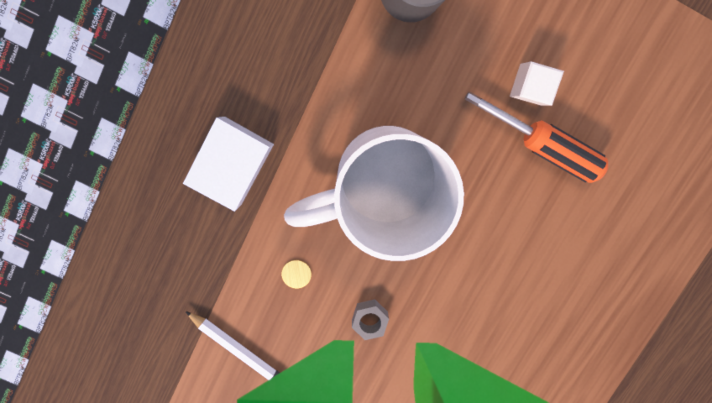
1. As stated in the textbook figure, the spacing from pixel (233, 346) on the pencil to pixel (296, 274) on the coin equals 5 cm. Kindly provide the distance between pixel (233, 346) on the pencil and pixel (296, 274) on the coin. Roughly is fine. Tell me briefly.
You said it's 5 cm.
